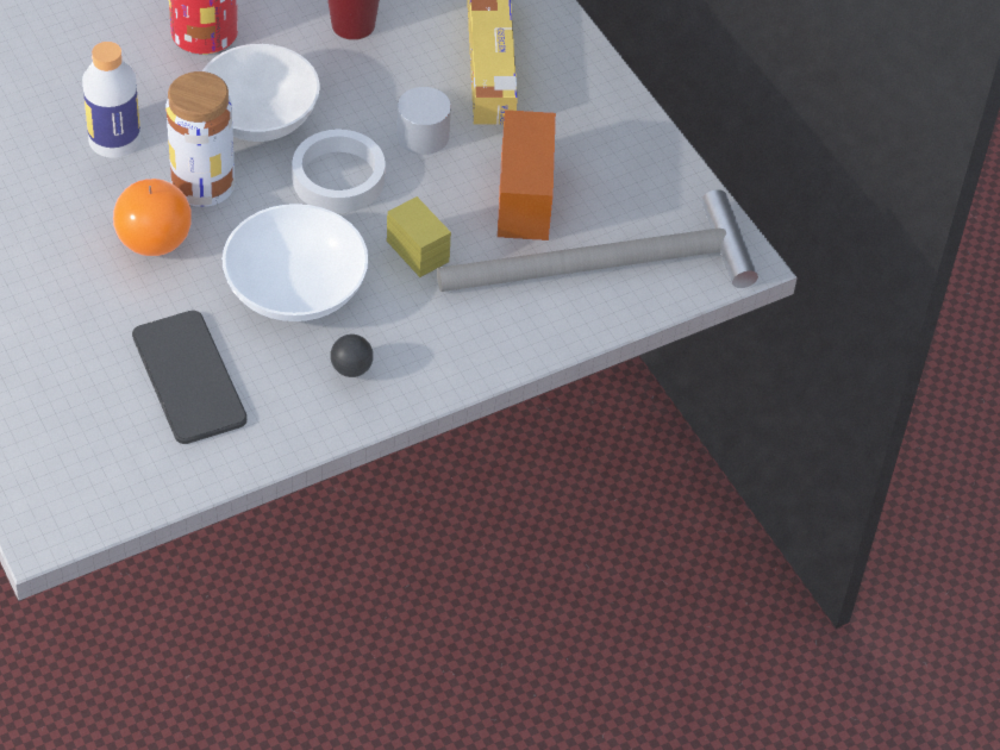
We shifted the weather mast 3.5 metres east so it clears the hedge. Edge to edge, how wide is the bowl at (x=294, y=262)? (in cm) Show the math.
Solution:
Depth ~ 248.5 cm
Edges: (223, 262), (367, 262)
Span in the image = 367 - 223 = 144 px
Focal length ~ 2490 px
True span = depth * span in the image / focal length = 248.5 * 144 / 2490 = 14.4 cm
